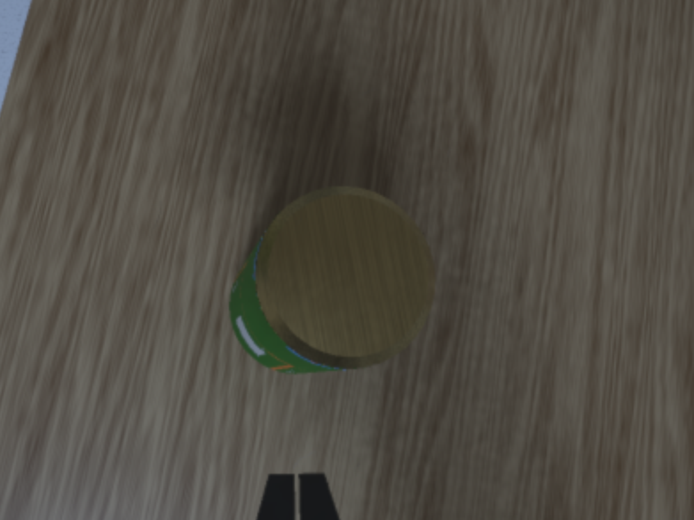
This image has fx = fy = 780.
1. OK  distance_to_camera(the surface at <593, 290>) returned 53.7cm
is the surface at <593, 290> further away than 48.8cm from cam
yes
